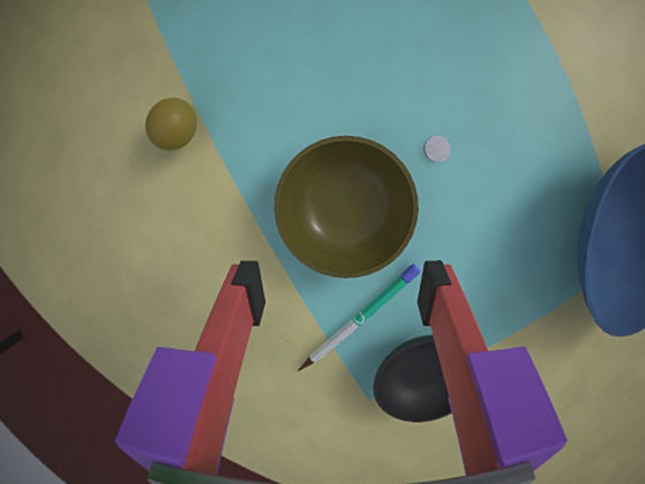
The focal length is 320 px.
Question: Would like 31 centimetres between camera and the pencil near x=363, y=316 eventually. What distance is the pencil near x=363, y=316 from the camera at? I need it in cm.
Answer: 22.5cm

